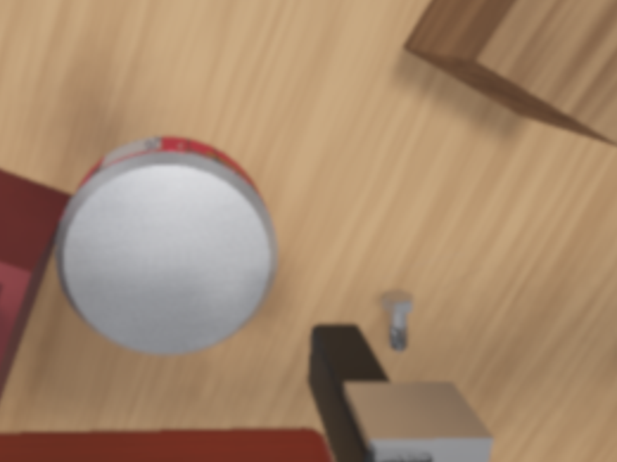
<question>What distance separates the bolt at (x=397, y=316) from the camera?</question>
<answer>Approximately 272 millimeters</answer>
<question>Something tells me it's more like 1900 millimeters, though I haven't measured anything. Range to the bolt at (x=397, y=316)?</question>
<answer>Approximately 272 millimeters</answer>
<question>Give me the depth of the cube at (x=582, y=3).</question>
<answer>Approximately 186 millimeters</answer>
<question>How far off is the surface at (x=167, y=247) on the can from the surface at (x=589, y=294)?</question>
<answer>Approximately 200 millimeters</answer>
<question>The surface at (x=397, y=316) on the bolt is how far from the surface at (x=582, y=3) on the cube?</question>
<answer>Approximately 140 millimeters</answer>
